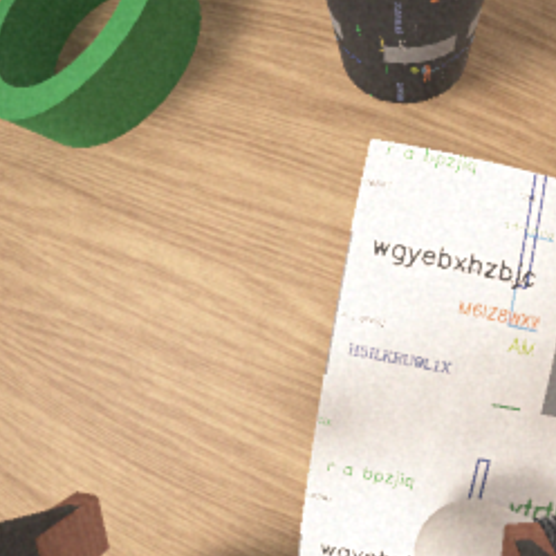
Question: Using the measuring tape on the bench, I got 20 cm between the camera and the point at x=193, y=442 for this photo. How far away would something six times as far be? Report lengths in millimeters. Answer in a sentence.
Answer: Going by the figure you gave, it's 1200 millimeters.

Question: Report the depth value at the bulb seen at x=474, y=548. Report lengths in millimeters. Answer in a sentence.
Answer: It's 110 millimeters away.

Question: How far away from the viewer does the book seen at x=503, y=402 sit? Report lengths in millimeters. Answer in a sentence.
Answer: The camera is 140 millimeters from the book seen at x=503, y=402.

